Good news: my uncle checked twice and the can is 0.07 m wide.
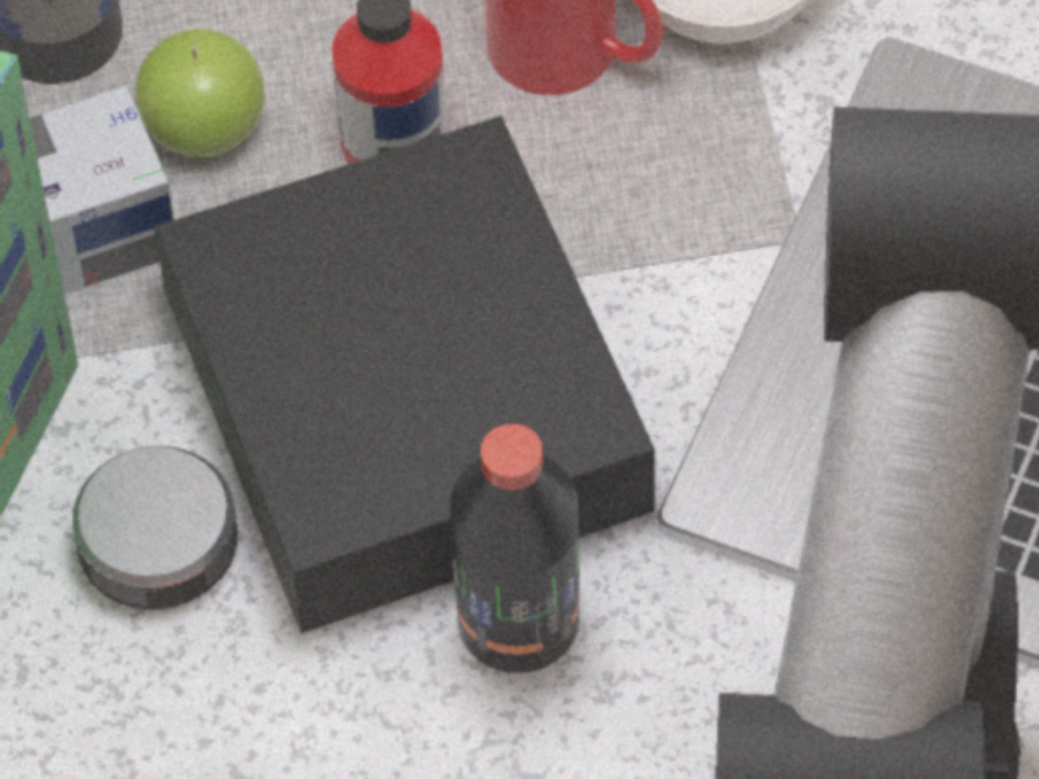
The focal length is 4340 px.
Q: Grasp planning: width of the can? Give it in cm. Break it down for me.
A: True span ≈ 7.0 cm, as given
So the width is 7.0 cm.
